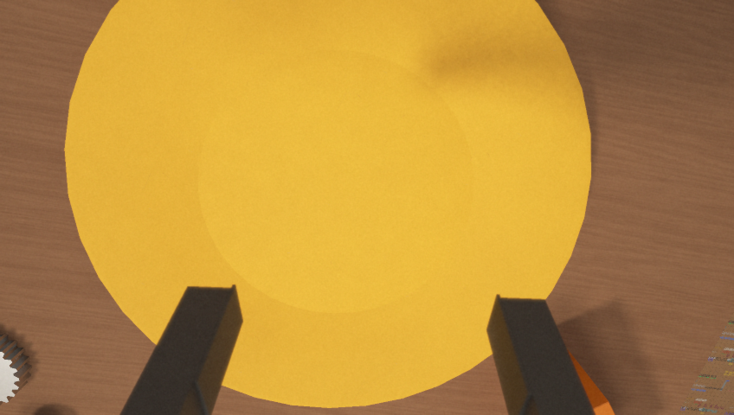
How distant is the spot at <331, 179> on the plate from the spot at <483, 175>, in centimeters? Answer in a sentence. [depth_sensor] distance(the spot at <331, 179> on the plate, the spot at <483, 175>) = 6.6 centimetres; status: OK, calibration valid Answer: It's 6.6 centimetres, as stated.
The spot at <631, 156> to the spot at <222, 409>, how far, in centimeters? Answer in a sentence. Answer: I get 23.7 centimetres.
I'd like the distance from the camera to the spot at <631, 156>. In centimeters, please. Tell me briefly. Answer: Depth: 18.6 centimetres.
